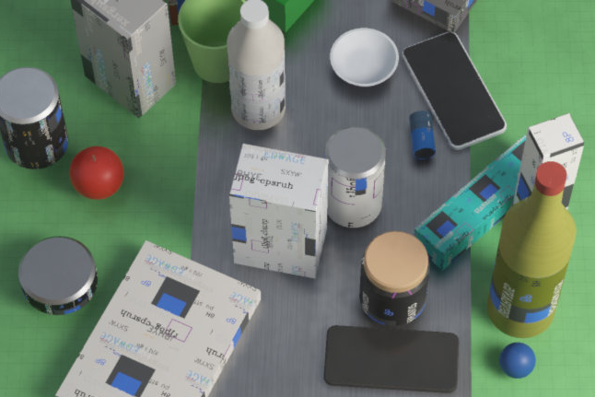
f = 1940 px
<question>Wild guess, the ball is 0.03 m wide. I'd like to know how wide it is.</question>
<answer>approx. 0.04 m</answer>
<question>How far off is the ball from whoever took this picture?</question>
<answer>approx. 2.1 m</answer>
